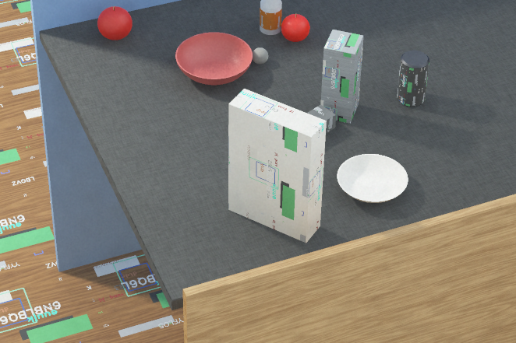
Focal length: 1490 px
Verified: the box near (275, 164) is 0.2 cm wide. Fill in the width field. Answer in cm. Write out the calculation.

0.2 cm can't be right, so I'll go by the picture.
Distance from the camera ≈ 304.5 cm
Opposite edges: (228, 162), (323, 168)
Size in pixels = sqrt((323 - 228)^2 + (168 - 162)^2) = 95 px
True size = distance from the camera * size in pixels / focal length = 304.5 * 95 / 1490 = 19.4 cm
